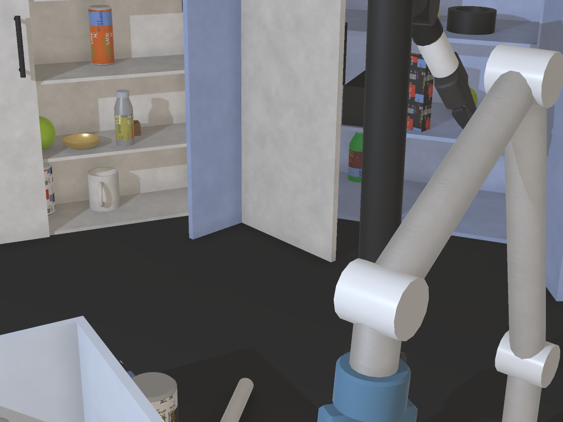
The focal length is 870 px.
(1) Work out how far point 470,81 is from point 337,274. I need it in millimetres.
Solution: roughly 706 mm
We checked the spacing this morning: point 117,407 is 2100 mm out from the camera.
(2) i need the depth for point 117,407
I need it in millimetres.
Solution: 2100 mm
